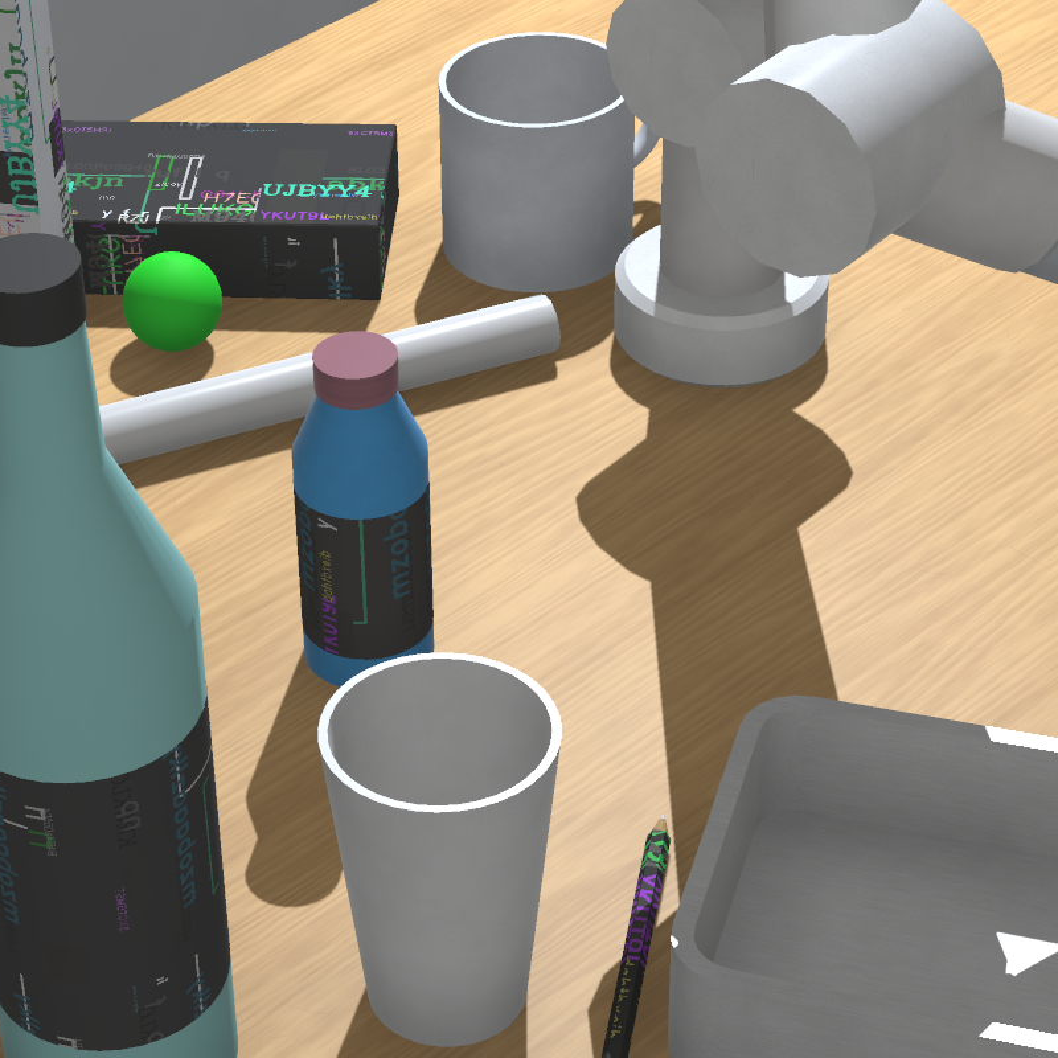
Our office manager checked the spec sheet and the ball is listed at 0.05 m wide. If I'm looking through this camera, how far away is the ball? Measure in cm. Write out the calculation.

Actual span = 5.0 cm, as given
Endpoints: (136, 336), (207, 266)
Apparent span = sqrt((207 - 136)**2 + (336 - 266)**2) = 100 px
Focal length ~ 3060 px
Depth = focal length * actual span / apparent span = 3060 * 5.0 / 100 = 153.0 cm
